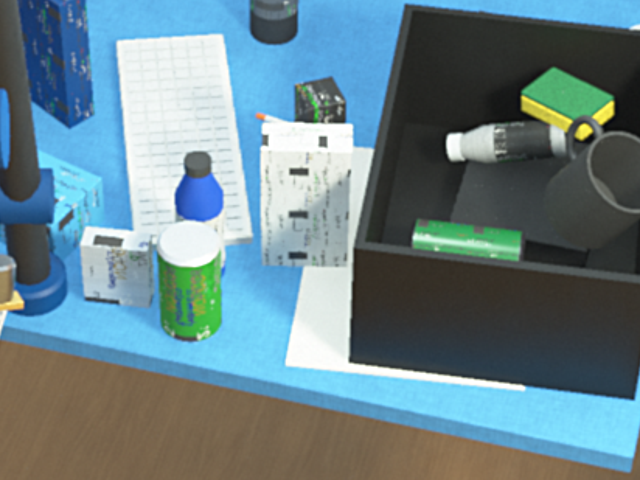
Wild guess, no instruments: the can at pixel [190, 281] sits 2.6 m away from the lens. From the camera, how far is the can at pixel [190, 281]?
about 2.16 m
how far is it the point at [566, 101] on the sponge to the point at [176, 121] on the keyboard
about 0.46 m
